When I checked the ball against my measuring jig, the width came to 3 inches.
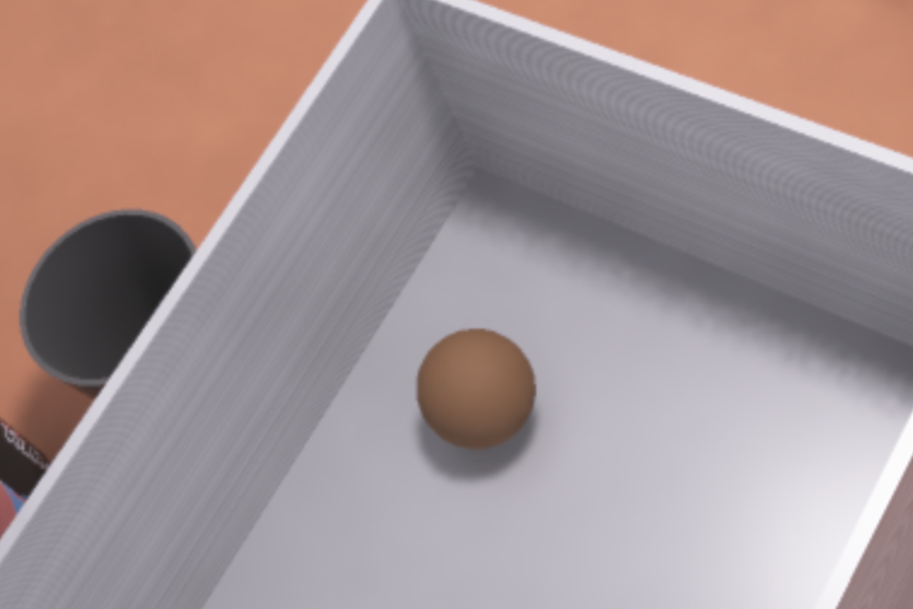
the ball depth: 44 inches
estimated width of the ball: 3 inches
